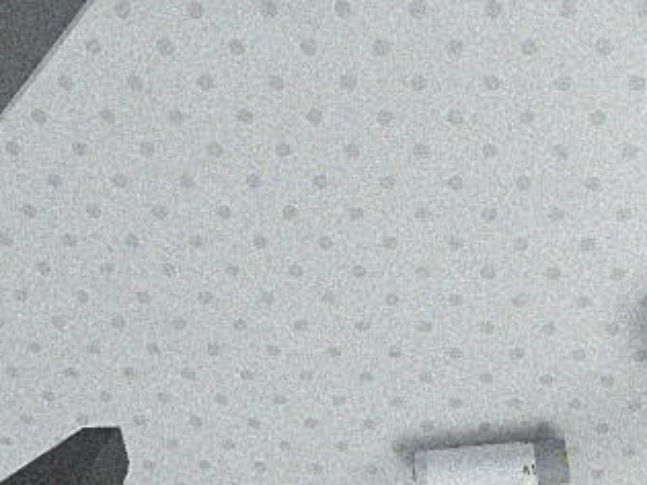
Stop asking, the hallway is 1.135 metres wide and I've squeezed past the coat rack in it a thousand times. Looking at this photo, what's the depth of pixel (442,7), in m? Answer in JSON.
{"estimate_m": 0.197}
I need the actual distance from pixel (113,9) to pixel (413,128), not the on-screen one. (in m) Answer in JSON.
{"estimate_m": 0.085}
